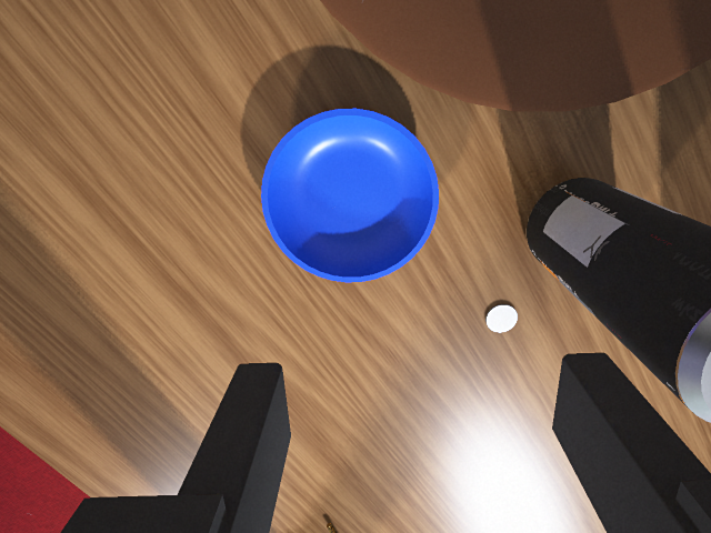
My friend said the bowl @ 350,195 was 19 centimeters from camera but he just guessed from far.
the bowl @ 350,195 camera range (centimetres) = 24
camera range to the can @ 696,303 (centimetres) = 13
